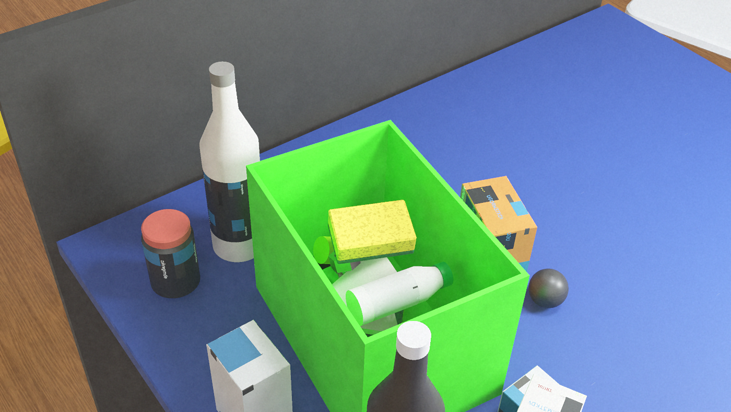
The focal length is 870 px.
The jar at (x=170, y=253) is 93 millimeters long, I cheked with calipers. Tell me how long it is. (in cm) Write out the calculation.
True size = 9.3 cm (your figure)
Answer: 9.3 cm
